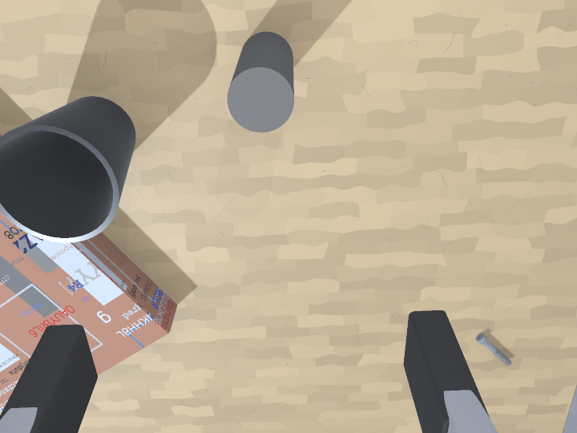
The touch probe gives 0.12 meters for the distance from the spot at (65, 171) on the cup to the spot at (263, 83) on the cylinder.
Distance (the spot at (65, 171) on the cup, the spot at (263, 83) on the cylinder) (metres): 0.12
